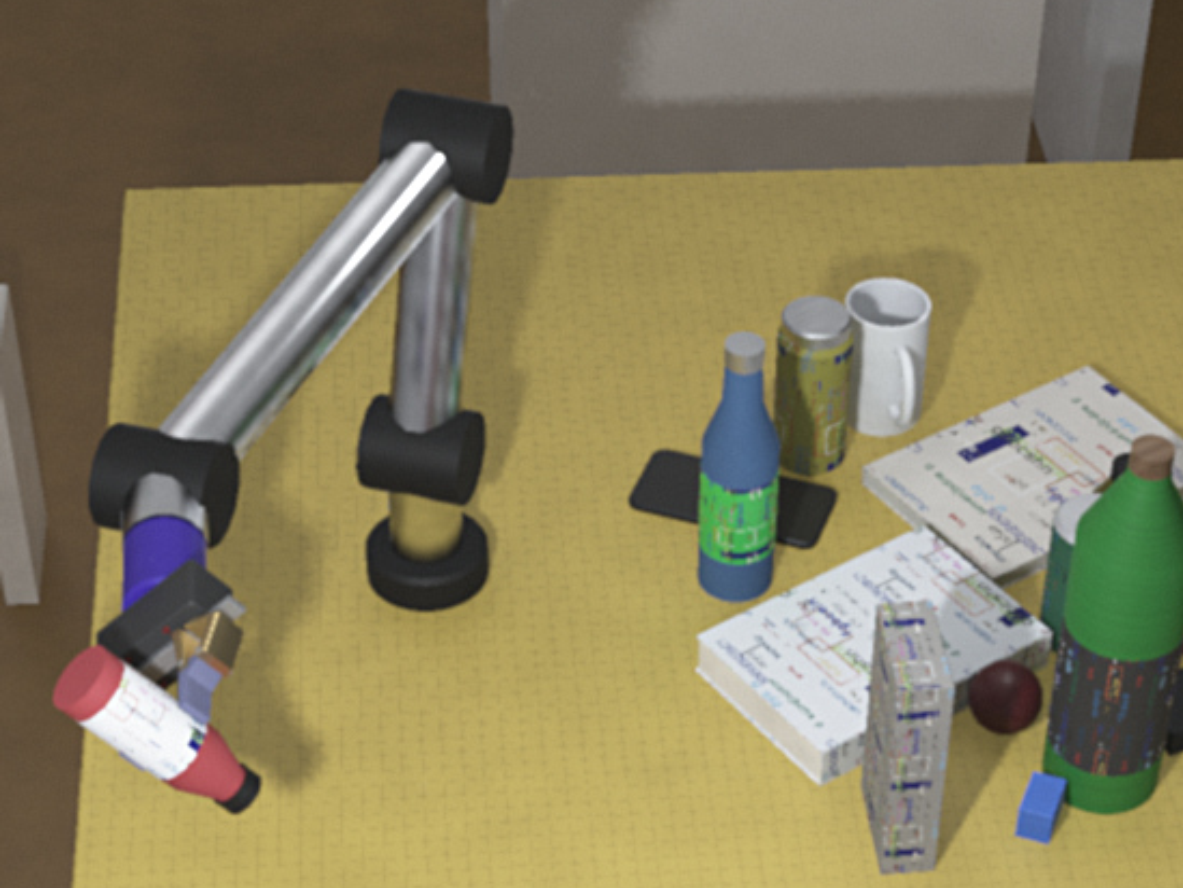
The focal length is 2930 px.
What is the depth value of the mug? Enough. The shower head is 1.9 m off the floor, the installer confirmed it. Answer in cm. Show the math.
True span ≈ 6.1 cm
Edge pixels: (852, 356), (925, 356)
Span in the image = 925 - 852 = 73 px
Distance from the camera = focal length · true span / span in the image = 2930 · 6.1 / 73 = 244.8 cm
